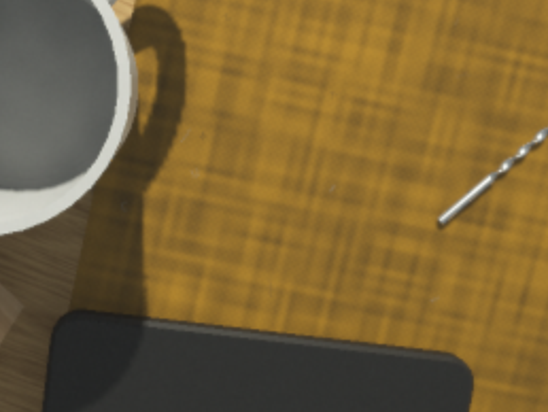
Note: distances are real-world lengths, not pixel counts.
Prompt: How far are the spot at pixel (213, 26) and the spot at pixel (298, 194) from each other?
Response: 6.5 cm.

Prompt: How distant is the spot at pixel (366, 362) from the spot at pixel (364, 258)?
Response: 3.6 cm.

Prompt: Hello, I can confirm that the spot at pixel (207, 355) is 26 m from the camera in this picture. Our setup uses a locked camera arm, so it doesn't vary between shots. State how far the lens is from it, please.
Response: Roughly 26.4 cm. The 26 m figure must have the wrong number or unit.

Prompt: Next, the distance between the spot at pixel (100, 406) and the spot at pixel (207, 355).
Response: 4.1 cm.

